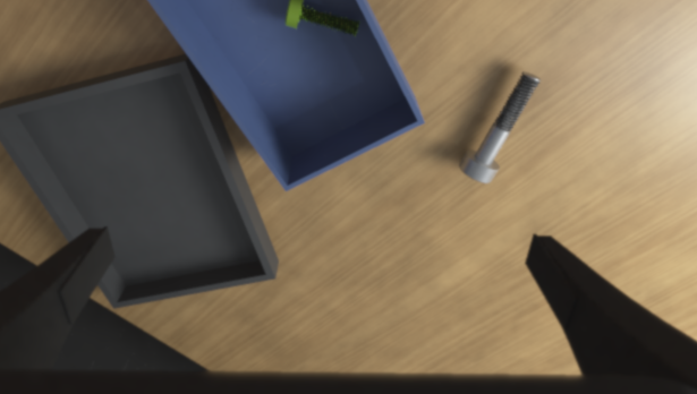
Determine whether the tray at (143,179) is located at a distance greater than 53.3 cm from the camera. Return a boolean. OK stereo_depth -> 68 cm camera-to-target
True
